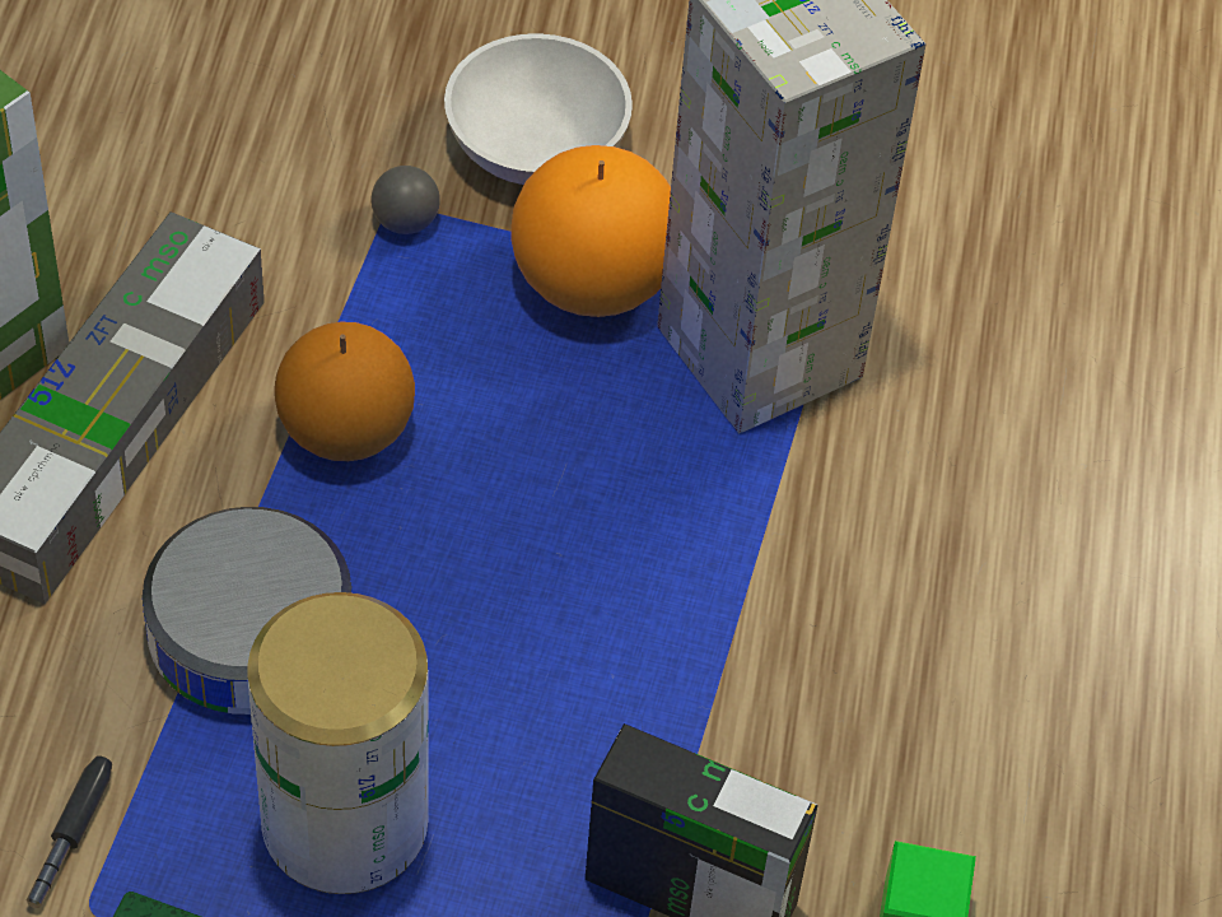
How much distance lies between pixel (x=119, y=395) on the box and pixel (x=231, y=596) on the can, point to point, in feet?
0.4 ft.
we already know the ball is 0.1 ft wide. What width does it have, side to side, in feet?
0.1 ft.
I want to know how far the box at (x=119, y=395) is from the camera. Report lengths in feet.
4.1 ft.
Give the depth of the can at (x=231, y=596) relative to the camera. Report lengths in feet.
4 ft.
